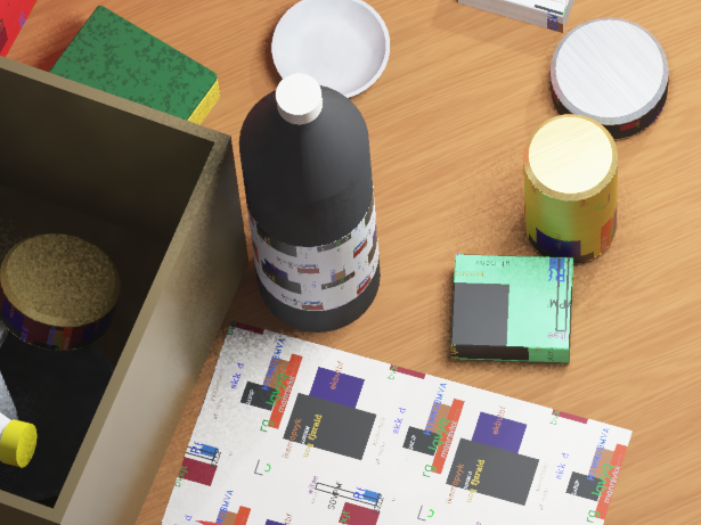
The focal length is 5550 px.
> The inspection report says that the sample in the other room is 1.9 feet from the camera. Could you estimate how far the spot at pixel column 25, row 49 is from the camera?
13.3 feet
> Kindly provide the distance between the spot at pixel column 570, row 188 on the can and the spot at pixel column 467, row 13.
0.8 feet
